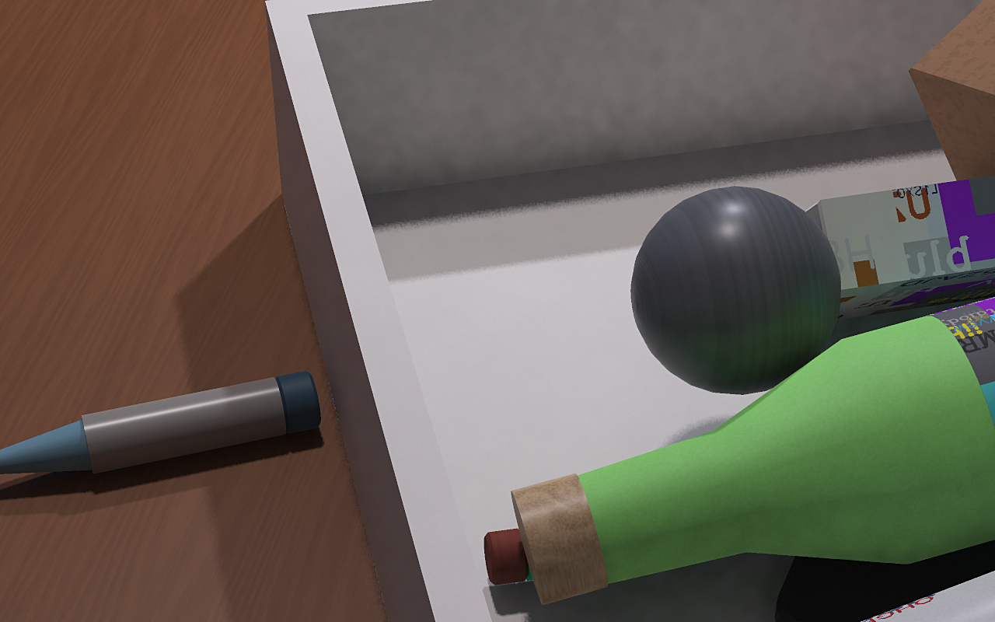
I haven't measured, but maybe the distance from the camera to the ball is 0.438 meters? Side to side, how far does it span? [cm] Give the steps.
Depth ≈ 52.2 cm
Edge pixels: (649, 350), (819, 229)
Span in the image = √((819 − 649)² + (350 − 229)²) = 209 px
Focal length ≈ 1960 px
True span = depth × span in the image ÷ focal length = 52.2 × 209 ÷ 1960 = 5.6 cm
